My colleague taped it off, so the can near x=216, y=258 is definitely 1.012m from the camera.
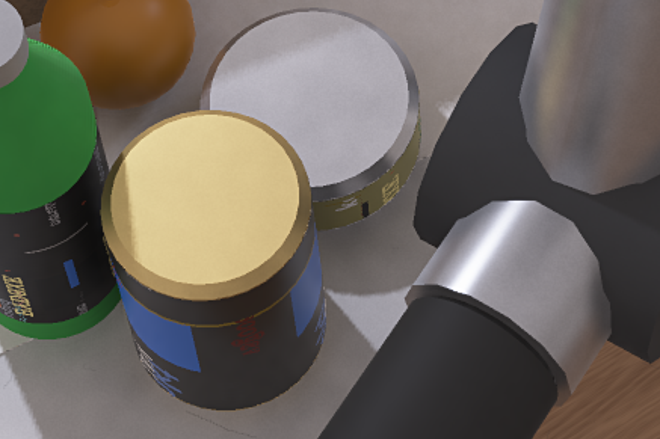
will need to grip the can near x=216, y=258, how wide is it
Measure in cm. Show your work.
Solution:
Depth ≈ 101.2 cm (as stated)
Endpoints: (117, 277), (318, 243)
Apparent span = √((318 - 117)² + (277 - 243)²) = 204 px
Focal length ≈ 2890 px
Real span = depth × apparent span / focal length = 101.2 × 204 / 2890 = 7.1 cm
